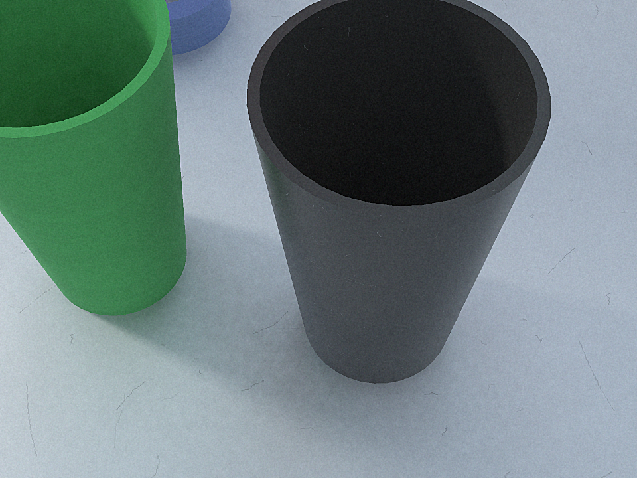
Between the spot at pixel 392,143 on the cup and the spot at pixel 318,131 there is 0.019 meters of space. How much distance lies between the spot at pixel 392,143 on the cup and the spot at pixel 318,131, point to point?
0.019 meters
